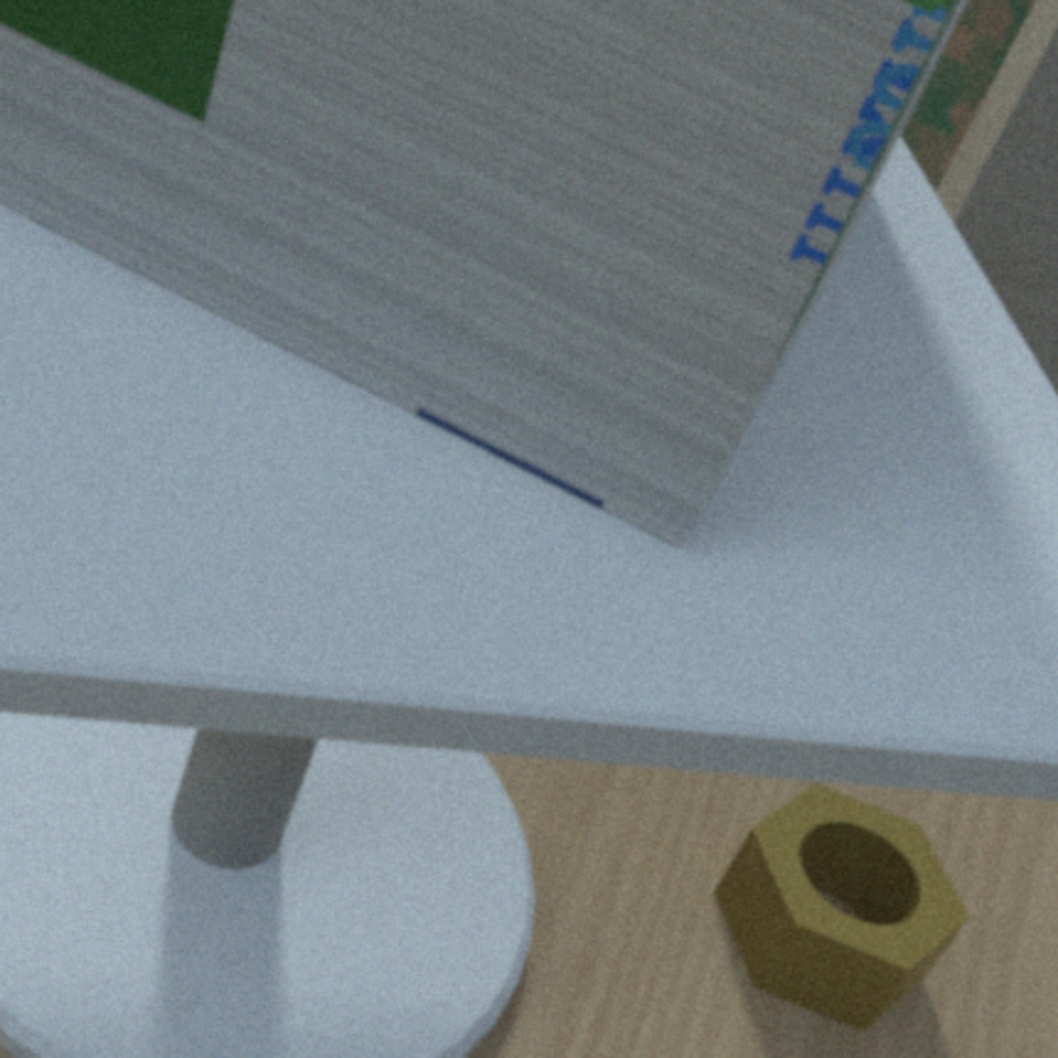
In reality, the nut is 4 cm wide.
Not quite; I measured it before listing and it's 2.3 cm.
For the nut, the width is 2.3 cm.
